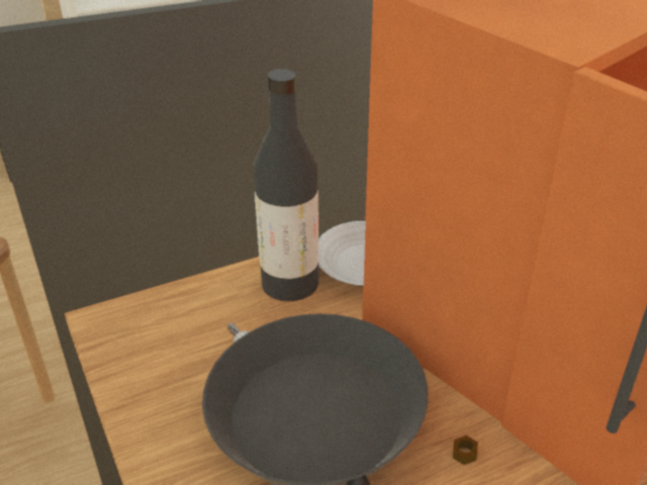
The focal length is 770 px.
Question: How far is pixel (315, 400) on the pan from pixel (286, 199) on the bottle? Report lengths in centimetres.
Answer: Around 23.5cm

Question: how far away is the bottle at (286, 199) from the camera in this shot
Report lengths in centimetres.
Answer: Around 90.2cm

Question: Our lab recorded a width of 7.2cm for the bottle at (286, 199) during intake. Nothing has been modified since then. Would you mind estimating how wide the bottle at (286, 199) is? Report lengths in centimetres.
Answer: 7.2cm

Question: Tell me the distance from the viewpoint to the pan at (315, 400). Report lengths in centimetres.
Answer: Around 86.5cm

